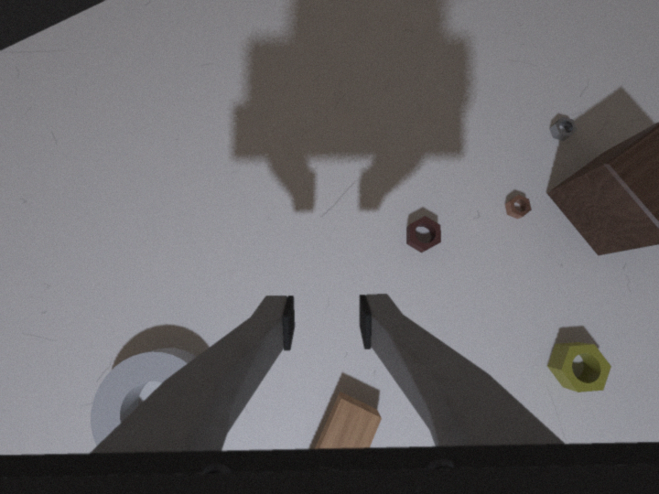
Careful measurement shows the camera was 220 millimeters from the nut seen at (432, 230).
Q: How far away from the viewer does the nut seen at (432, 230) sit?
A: The camera is 220 millimeters from the nut seen at (432, 230).
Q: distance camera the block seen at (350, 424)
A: It's 191 millimeters away.
